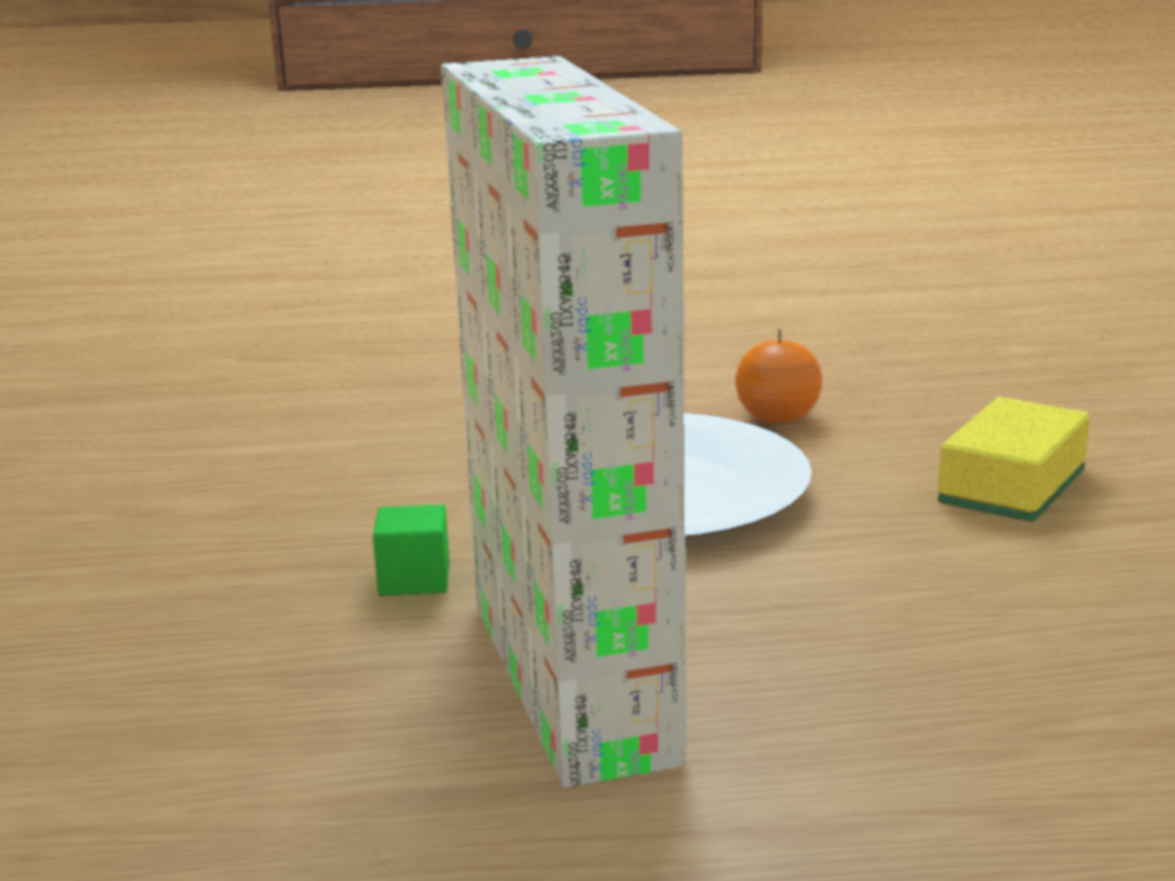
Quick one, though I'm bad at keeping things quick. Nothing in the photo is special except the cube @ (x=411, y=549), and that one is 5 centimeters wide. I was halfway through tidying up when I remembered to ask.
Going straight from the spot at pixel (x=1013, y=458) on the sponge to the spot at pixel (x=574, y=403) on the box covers 50 centimeters.
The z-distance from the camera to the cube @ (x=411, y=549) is 116 centimeters.
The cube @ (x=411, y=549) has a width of 5 centimeters.
